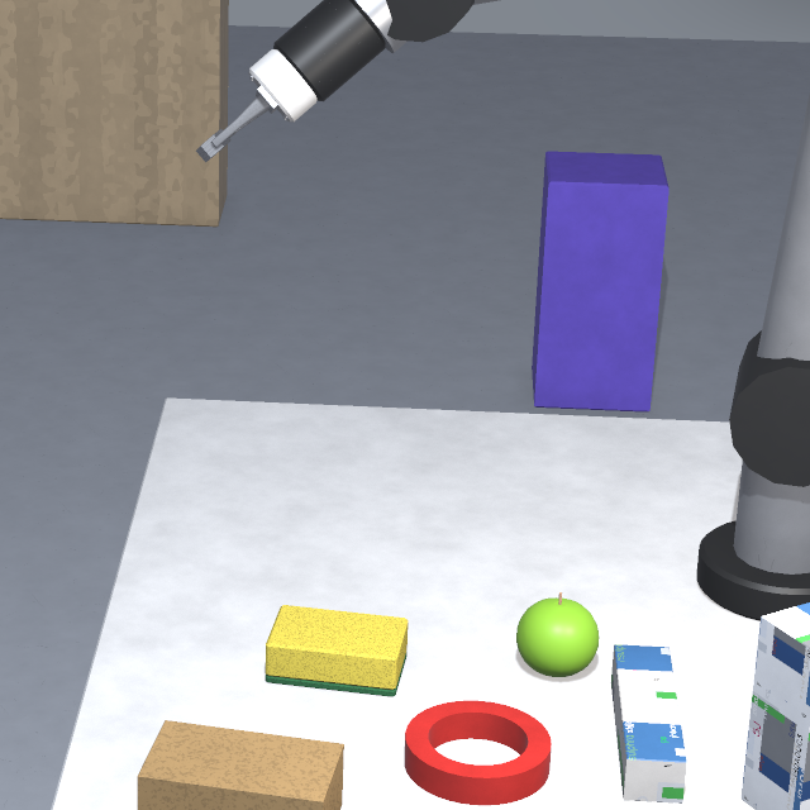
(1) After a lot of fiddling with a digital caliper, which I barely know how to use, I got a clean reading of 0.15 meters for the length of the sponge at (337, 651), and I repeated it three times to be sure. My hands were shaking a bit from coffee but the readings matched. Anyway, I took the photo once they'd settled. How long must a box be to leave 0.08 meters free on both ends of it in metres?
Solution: 0.31 meters
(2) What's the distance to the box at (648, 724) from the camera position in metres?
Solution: 2.47 meters
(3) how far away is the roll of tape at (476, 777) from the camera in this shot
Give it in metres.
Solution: 2.41 meters
